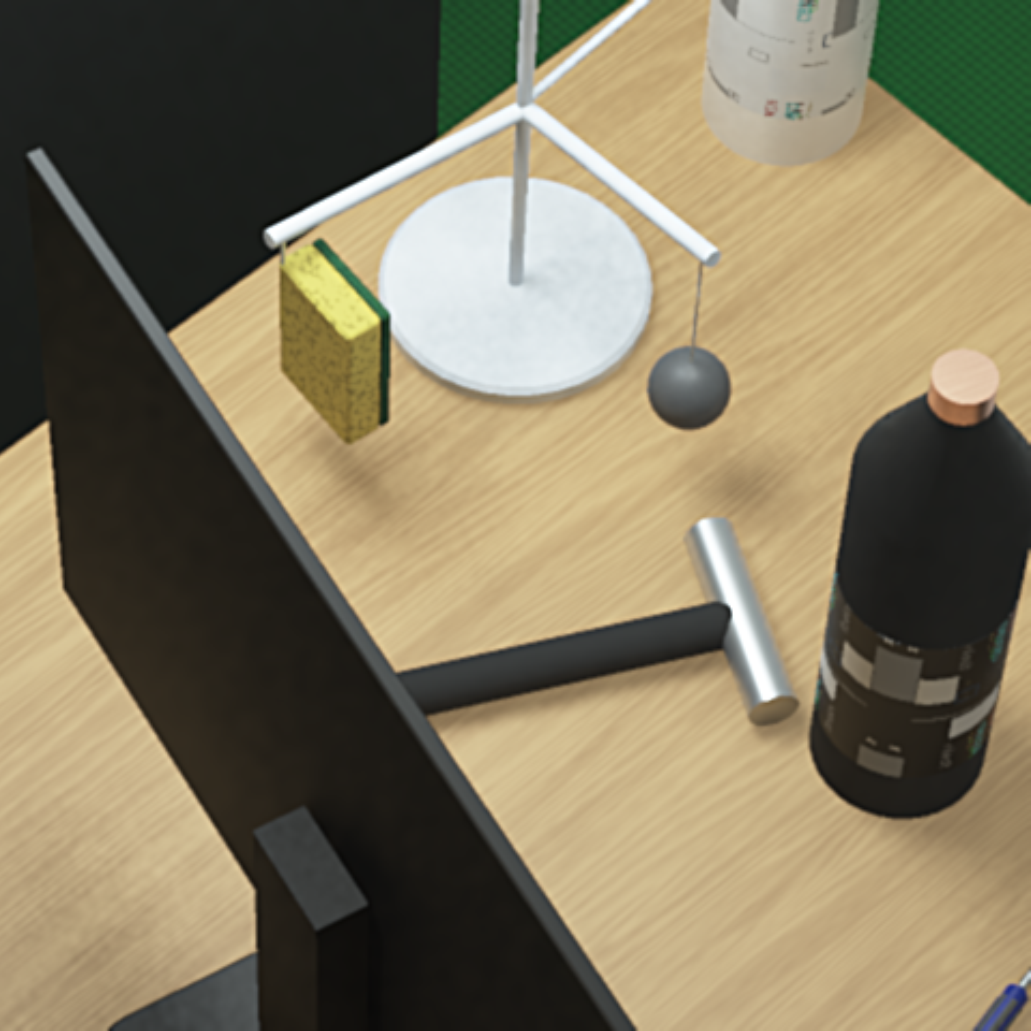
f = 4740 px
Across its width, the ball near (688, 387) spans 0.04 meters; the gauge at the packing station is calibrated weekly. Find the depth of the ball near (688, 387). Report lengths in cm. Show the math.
Actual size ~ 4.0 cm, as given
Edges: (647, 387), (731, 387)
Size in pixels = 731 - 647 = 84 px
Distance from the camera = focal length * actual size / size in pixels = 4740 * 4.0 / 84 = 225.7 cm
